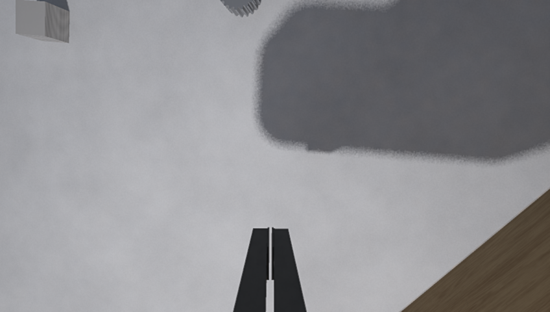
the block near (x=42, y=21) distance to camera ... 0.22 m.
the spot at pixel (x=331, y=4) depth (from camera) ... 0.22 m.
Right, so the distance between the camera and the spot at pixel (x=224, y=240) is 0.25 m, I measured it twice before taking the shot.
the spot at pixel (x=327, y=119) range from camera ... 0.23 m.
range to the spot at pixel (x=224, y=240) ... 0.25 m.
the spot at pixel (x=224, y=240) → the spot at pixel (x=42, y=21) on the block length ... 0.19 m.
